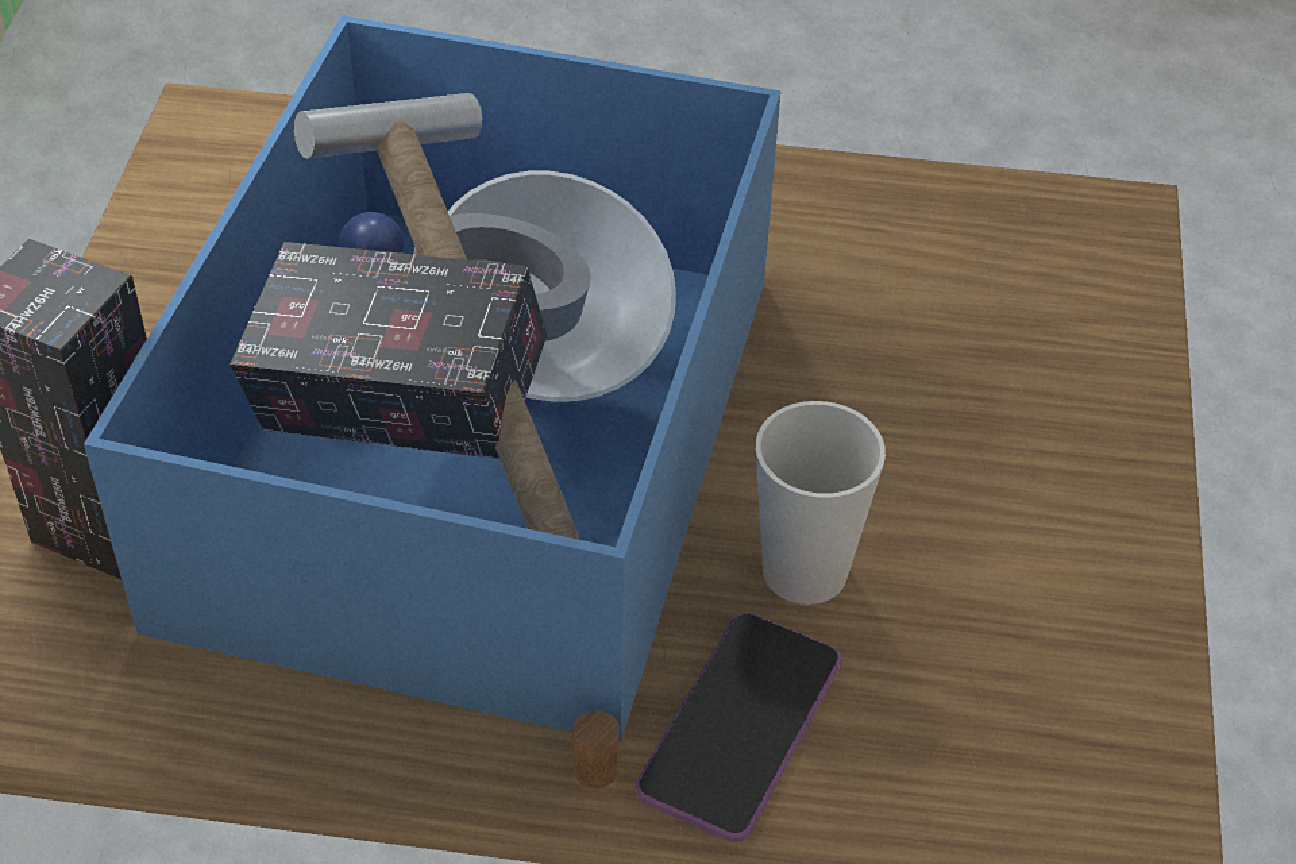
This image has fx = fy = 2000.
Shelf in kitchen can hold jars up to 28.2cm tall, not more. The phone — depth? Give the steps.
Real span ~ 7.1 cm
Endpoints: (686, 696), (793, 754)
Apparent span = sqrt((793 - 686)**2 + (754 - 696)**2) = 122 px
Distance from the camera = focal length * real span / apparent span = 2000 * 7.1 / 122 = 116.4 cm
